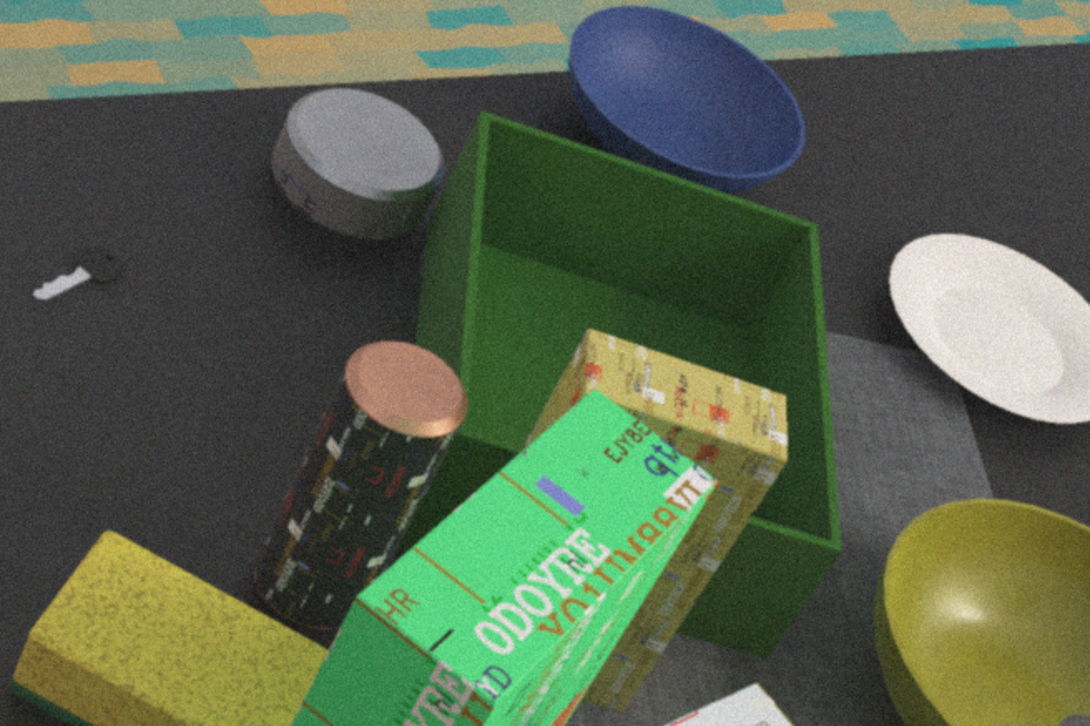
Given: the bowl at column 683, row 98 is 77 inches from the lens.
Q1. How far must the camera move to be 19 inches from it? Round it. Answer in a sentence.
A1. That comes to 58 inches.

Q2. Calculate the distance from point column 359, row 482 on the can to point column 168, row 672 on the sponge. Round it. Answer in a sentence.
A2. I get 6 inches.

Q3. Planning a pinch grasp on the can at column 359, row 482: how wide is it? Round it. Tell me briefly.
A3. 3 inches wide.

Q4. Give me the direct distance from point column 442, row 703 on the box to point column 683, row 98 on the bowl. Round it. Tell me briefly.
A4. 37 inches

